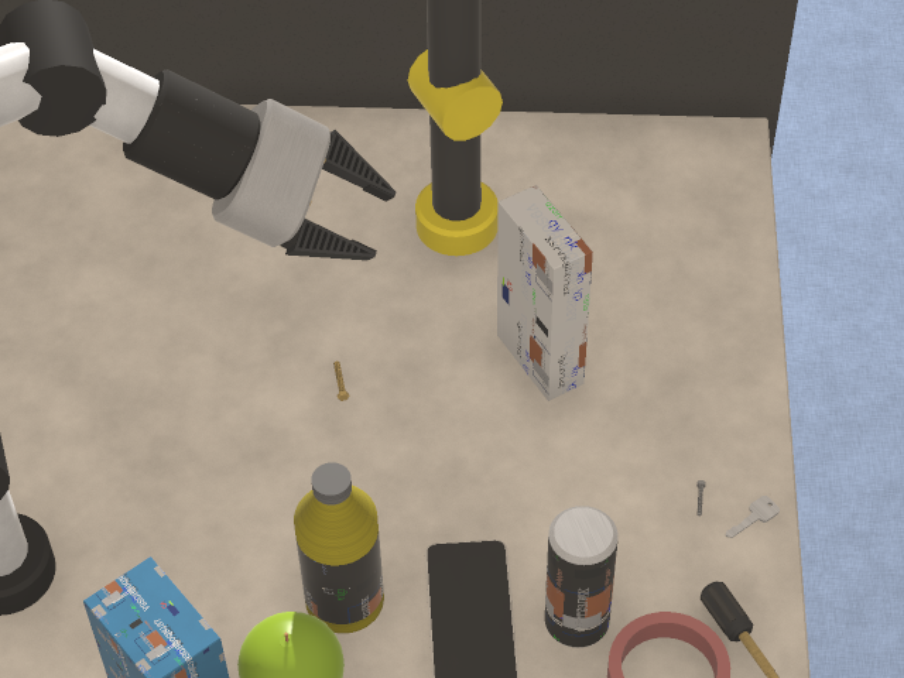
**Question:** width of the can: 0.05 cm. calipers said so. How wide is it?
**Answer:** Roughly 0.05 meters. The 0.05 cm figure must have the wrong number or unit.

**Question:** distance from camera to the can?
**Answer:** ~1.43 meters.

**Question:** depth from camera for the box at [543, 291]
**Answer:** ~1.58 meters.

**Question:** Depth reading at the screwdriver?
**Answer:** ~1.51 meters.

